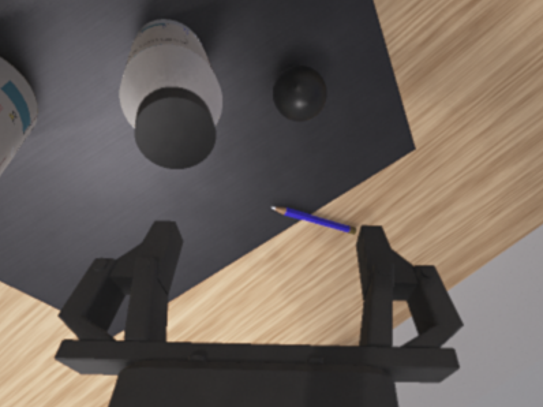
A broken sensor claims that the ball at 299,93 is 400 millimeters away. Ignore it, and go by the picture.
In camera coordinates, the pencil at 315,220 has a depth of 340 millimeters.
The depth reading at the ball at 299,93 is 225 millimeters.
